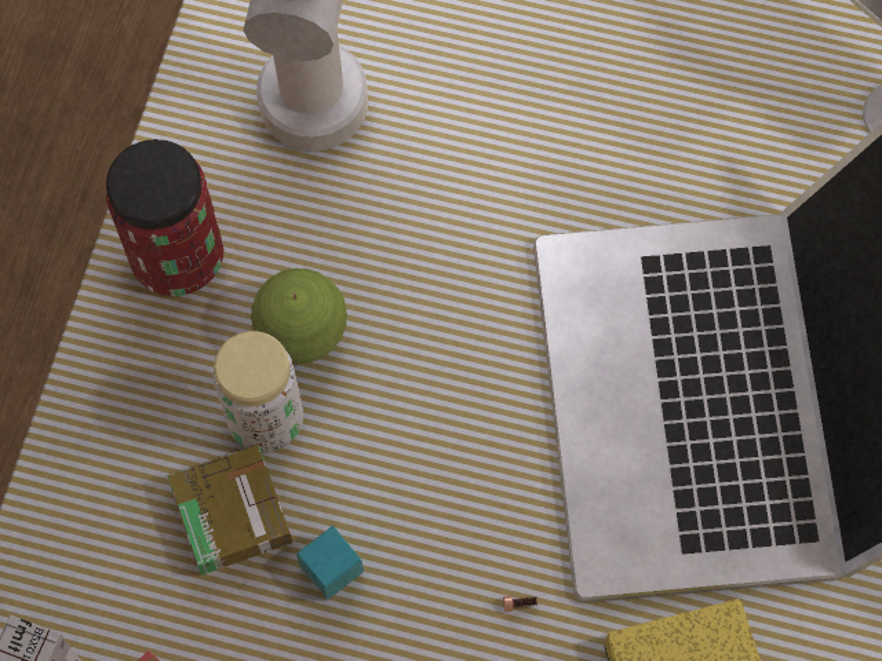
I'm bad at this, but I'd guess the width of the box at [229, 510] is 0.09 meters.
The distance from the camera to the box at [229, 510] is 1.65 meters.
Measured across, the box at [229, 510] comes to 0.08 meters.
